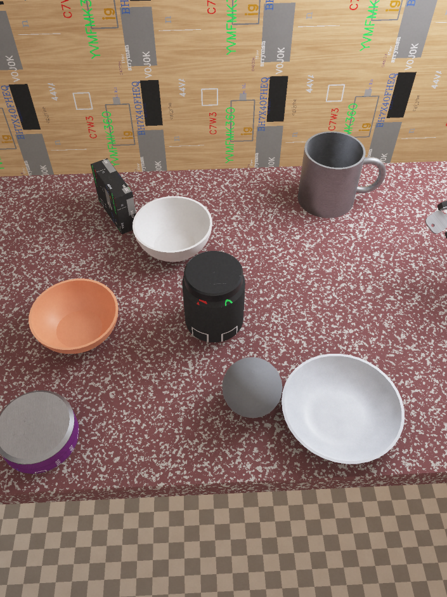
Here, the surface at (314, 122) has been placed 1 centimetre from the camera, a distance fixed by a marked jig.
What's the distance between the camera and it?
It looks closer to 111.7 centimetres, so I'd double-check that 1 centimetre.
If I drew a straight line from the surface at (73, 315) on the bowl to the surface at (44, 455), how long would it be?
20.2 centimetres
